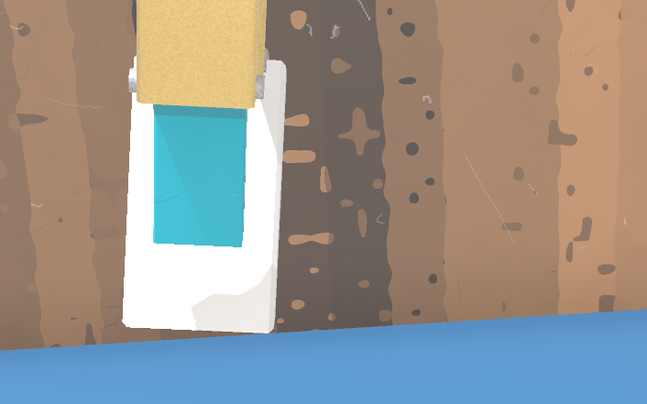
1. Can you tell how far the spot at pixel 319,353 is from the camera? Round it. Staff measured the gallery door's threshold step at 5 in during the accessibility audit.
About 34 in
